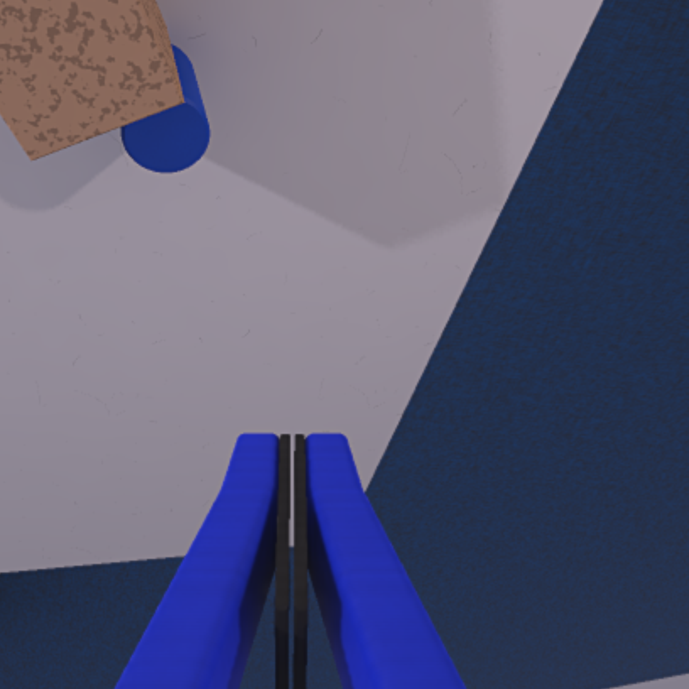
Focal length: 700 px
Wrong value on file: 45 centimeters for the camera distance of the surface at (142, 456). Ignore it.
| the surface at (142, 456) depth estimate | 43.8 centimeters |
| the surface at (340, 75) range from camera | 29.5 centimeters |
